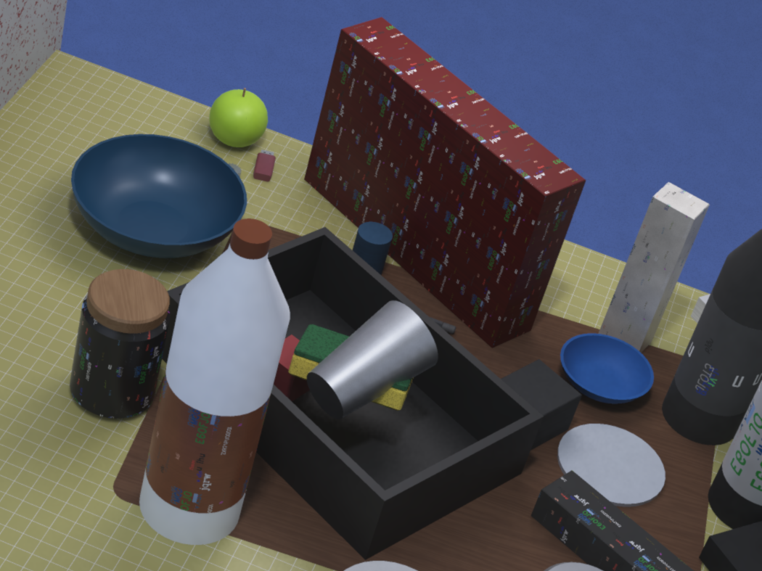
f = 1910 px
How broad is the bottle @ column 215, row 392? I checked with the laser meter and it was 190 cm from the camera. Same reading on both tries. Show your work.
Distance ≈ 190.0 cm (from the question)
Endpoints: (166, 368), (270, 394)
Apparent size = √((270 - 166)² + (394 - 368)²) = 107 px
True size = distance × apparent size / focal length = 190.0 × 107 / 1910 = 10.6 cm
